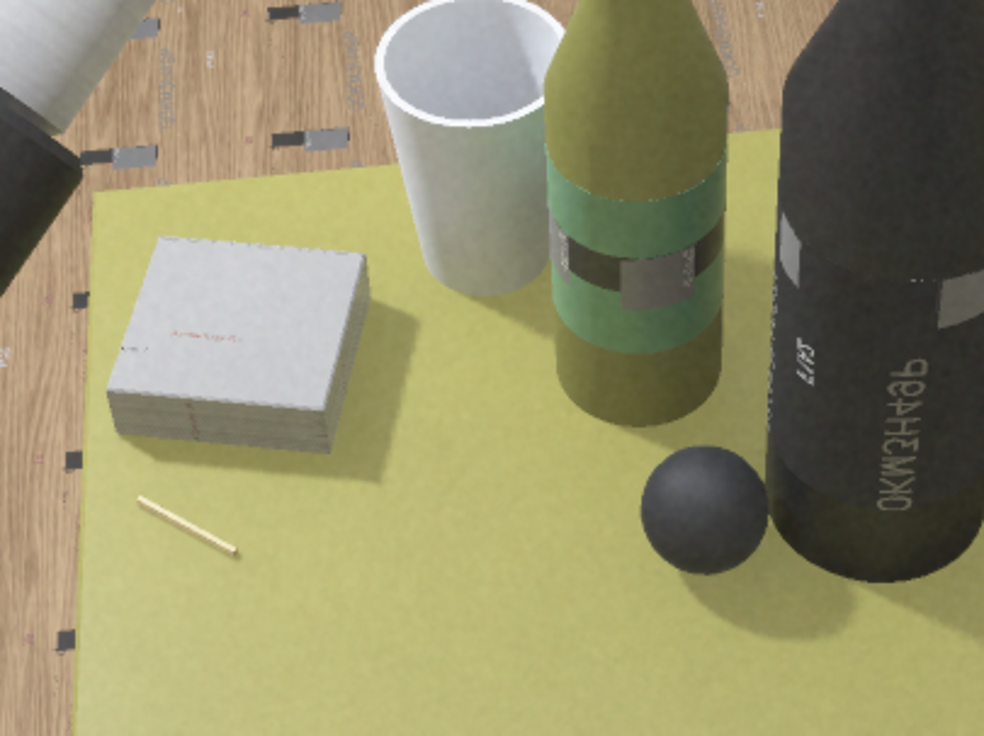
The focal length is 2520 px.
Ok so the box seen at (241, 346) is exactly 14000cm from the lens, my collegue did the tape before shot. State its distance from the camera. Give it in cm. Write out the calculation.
14000cm can't be right, so I'll go by the picture.
Physical size ≈ 8.1 cm
Endpoints: (127, 332), (355, 354)
Size in the image = sqrt((355 - 127)^2 + (354 - 332)^2) = 229 px
Distance = focal length * physical size / size in the image = 2520 * 8.1 / 229 = 89.1 cm
